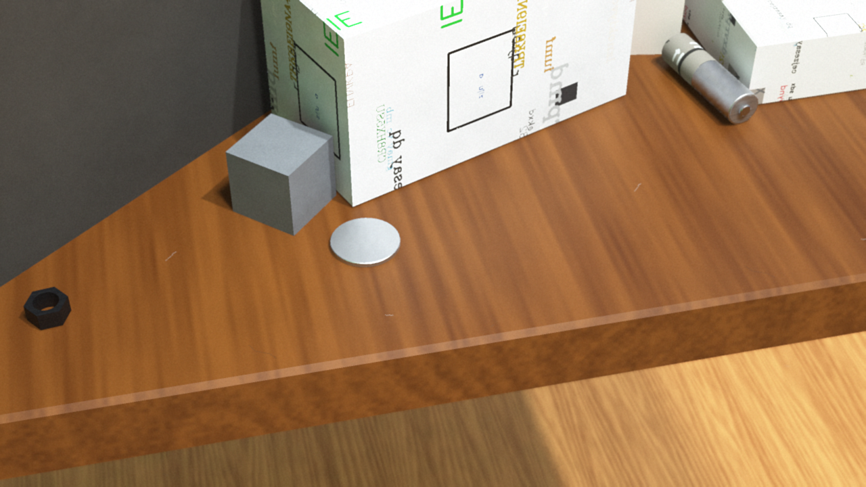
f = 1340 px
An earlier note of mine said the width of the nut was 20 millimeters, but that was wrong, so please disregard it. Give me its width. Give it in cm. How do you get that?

Distance ~ 44.8 cm
Opposite edges: (25, 313), (69, 303)
Size in pixels = sqrt((69 - 25)**2 + (313 - 303)**2) = 45 px
True size = distance * size in pixels / focal length = 44.8 * 45 / 1340 = 1.5 cm
